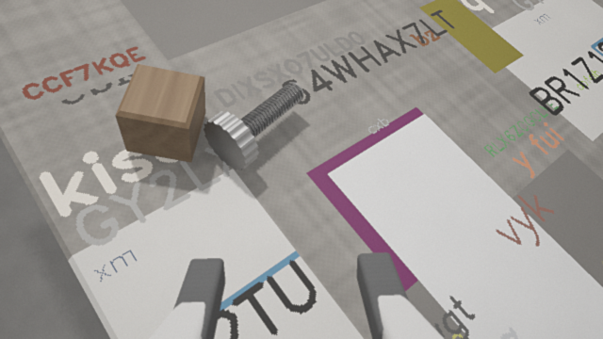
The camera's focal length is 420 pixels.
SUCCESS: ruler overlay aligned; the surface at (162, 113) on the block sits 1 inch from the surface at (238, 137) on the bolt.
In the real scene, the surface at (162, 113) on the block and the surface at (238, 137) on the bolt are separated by 1 inch, point to point.
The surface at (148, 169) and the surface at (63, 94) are 1.8 inches apart.
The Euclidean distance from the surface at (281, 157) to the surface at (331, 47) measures 2.7 inches.
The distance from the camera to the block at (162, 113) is 5.4 inches.
